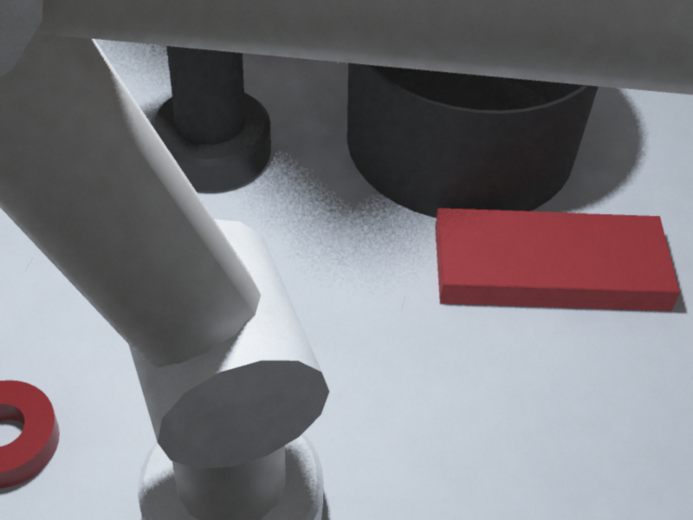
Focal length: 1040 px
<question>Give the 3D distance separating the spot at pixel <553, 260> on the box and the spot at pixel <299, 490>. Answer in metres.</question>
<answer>Roughly 0.27 m.</answer>
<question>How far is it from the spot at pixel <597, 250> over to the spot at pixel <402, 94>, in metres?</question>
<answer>I get 0.186 m.</answer>
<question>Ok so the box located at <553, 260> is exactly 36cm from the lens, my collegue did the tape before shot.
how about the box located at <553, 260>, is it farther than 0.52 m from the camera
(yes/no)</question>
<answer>No</answer>
